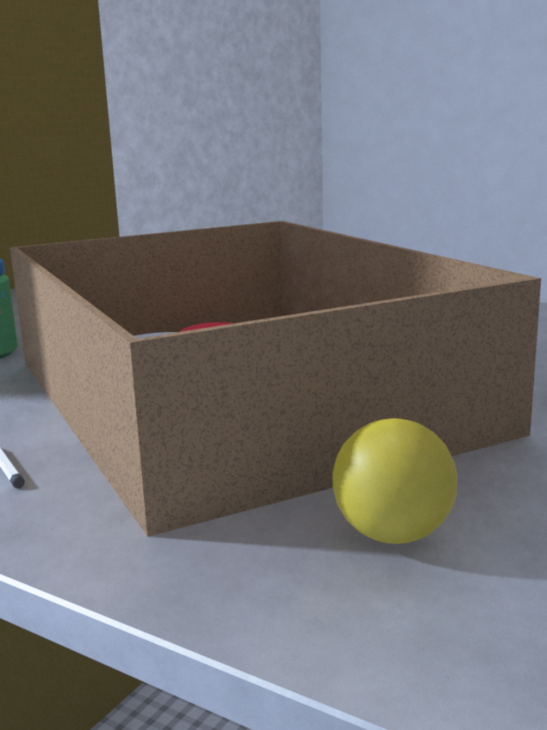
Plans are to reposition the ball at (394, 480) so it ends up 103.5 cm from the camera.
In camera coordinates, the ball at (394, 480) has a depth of 42 cm.
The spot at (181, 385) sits 45.7 cm from the camera.
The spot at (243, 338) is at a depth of 46.7 cm.
